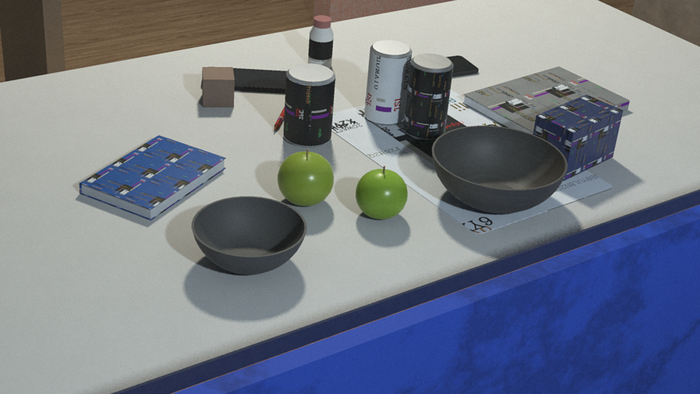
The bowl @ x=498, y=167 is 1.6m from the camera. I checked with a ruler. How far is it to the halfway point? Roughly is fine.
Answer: 0.8m
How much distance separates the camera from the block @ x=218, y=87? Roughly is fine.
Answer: 1.7m
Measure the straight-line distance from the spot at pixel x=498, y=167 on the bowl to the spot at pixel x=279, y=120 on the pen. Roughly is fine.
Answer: 0.3m
